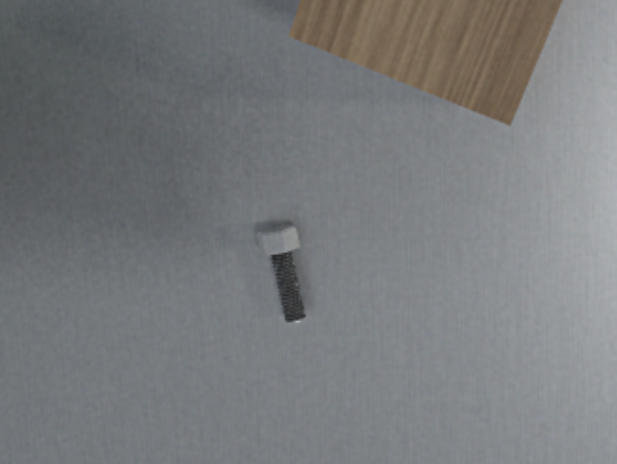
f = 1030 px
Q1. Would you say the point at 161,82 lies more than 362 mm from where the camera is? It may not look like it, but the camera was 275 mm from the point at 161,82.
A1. no

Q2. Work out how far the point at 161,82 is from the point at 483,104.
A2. 99 mm

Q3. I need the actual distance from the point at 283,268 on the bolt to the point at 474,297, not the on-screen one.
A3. 51 mm

